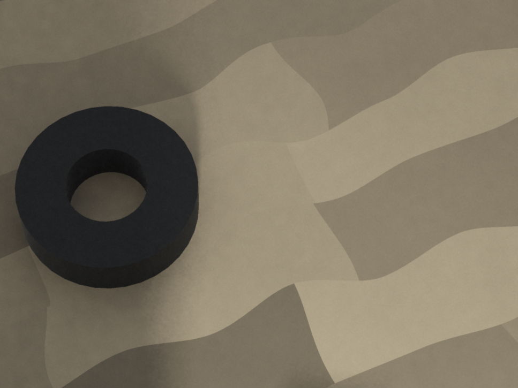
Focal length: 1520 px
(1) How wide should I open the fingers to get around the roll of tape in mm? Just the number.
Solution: 70
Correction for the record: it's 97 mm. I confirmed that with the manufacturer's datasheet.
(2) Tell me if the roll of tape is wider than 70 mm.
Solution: yes
